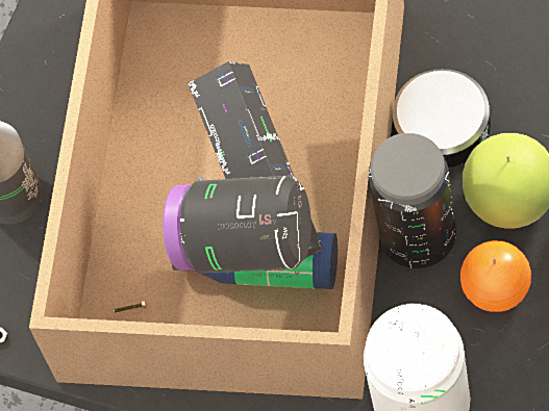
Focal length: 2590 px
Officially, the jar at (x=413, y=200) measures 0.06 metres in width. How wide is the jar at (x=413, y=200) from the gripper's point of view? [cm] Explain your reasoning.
Actual size ≈ 6.0 cm, as given
There's nothing to calculate: the width is 6.0 cm.
